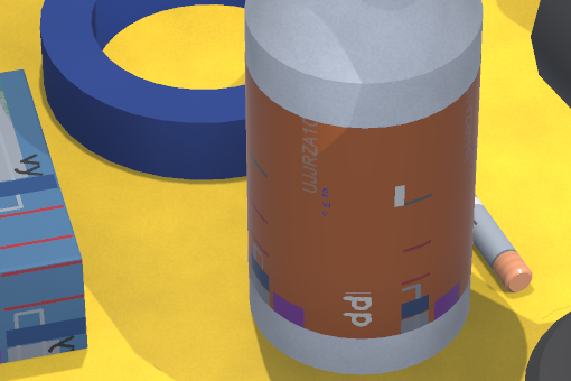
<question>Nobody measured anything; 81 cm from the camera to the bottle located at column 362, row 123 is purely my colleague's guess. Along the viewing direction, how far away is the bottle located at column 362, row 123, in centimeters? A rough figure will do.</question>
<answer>89 cm.</answer>
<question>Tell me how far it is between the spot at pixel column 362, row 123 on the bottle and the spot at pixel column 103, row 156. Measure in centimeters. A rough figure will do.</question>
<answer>16 cm.</answer>
